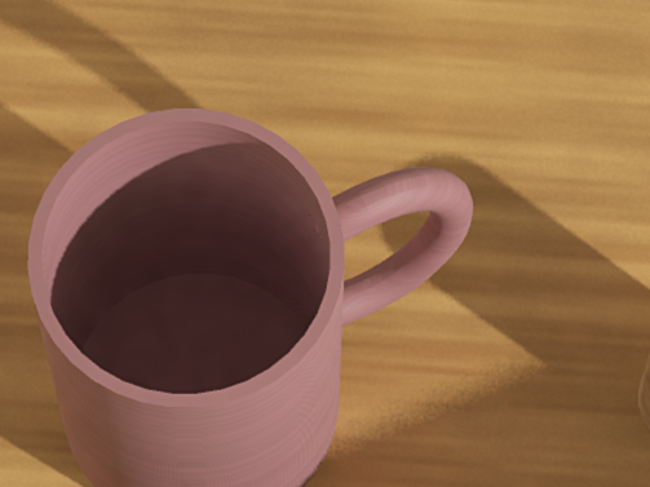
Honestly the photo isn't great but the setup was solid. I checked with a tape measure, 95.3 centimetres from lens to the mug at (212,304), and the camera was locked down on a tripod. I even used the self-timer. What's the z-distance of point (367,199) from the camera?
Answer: 85.3 centimetres
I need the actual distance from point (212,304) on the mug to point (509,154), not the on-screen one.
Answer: 9.9 centimetres
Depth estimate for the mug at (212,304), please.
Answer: 95.3 centimetres
